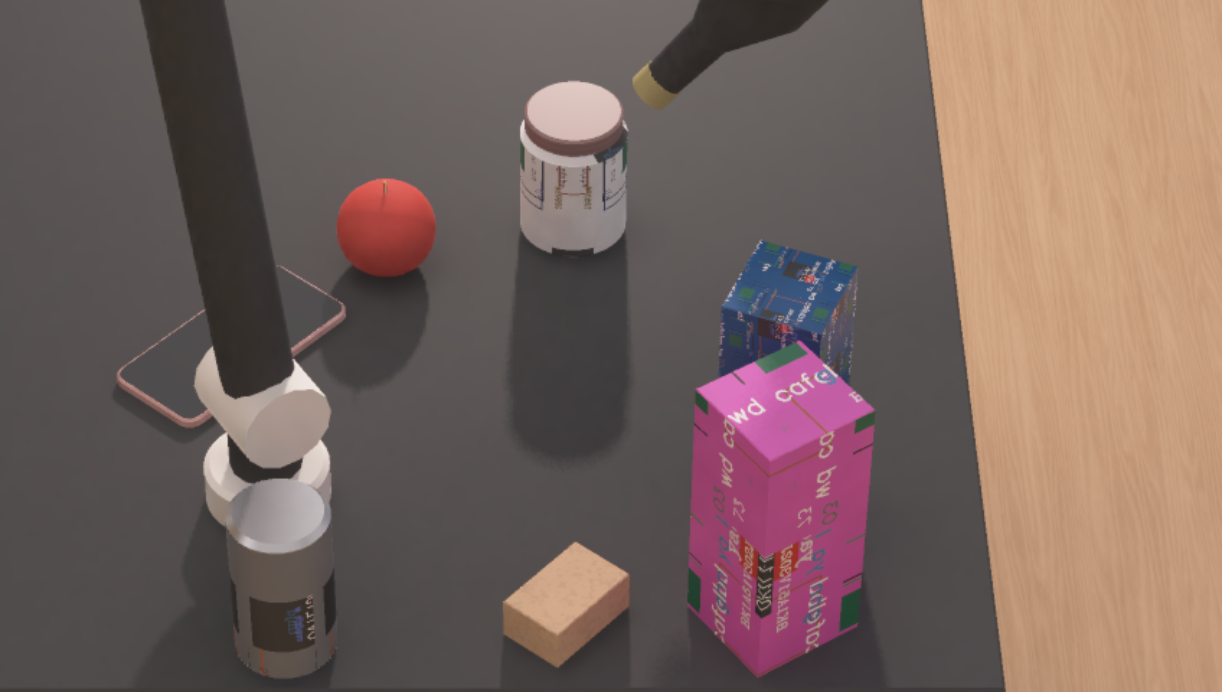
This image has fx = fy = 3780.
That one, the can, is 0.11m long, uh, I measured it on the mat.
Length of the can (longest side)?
0.11m
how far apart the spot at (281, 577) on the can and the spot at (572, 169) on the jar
0.37m
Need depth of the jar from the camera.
2.2m
